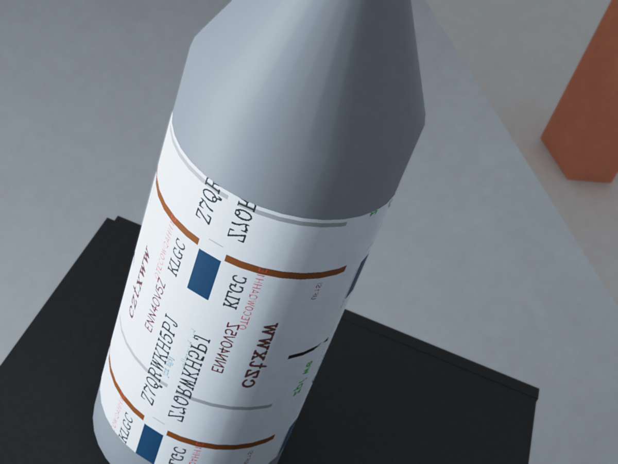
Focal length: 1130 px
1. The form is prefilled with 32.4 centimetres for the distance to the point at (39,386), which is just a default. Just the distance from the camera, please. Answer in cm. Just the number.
40
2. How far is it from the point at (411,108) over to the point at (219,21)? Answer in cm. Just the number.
5.7
